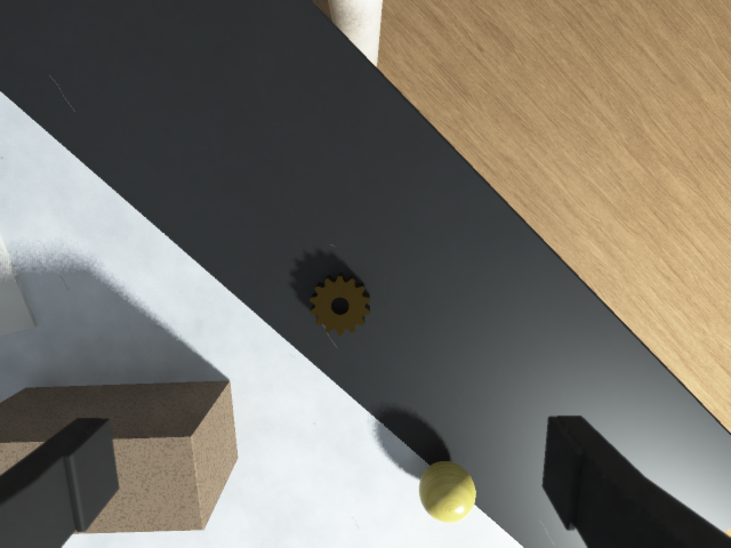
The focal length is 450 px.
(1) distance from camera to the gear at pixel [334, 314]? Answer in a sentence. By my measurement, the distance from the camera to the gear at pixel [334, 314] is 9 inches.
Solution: The gear at pixel [334, 314] sits 9 inches from the camera.
